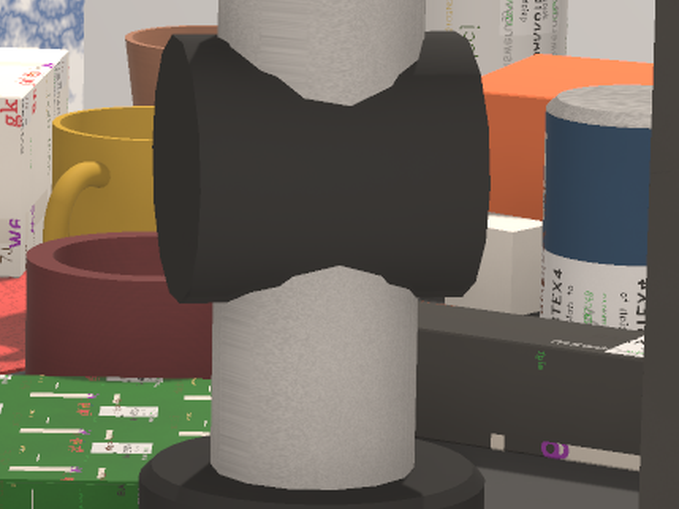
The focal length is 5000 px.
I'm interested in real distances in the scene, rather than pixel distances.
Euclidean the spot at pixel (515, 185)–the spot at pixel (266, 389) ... 1.6 ft
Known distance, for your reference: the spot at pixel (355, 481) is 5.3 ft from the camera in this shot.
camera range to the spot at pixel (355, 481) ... 5.3 ft
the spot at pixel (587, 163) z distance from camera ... 6.2 ft
